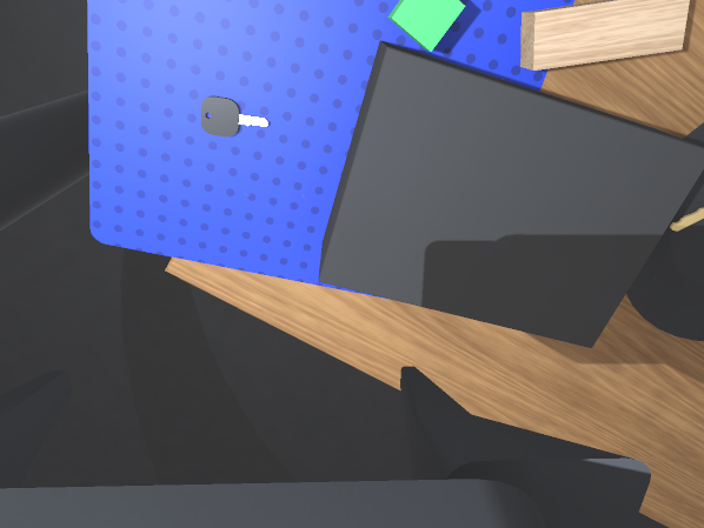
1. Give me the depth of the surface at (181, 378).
About 1.455 m.
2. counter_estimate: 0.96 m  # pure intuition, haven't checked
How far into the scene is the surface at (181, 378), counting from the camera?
About 1.455 m.
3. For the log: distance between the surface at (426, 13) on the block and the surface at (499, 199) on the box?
About 0.116 m.
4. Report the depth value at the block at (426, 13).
About 0.285 m.
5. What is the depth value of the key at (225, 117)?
About 0.337 m.
